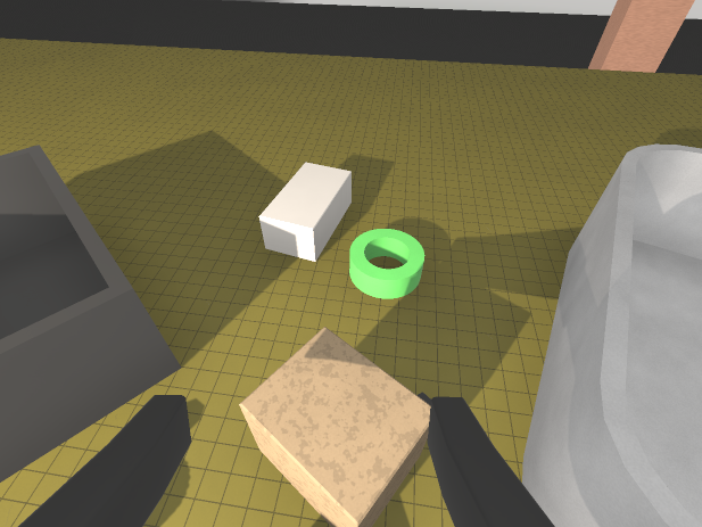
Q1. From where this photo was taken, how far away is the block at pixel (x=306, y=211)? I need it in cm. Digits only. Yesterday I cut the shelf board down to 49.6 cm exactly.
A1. 27.2

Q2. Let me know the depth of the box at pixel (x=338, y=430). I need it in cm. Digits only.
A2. 14.2

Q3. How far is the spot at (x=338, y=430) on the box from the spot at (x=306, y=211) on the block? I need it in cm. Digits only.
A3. 16.7

